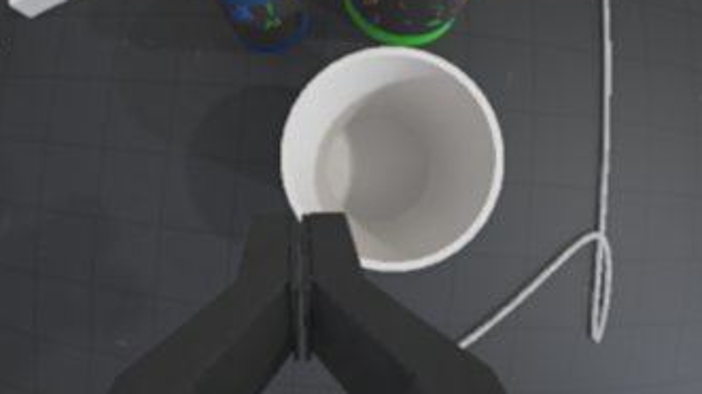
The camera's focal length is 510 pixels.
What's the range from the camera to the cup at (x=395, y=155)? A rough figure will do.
27 centimeters
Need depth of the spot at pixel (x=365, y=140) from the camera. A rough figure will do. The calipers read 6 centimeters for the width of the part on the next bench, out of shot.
27 centimeters
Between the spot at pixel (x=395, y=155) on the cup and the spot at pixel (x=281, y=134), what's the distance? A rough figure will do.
6 centimeters
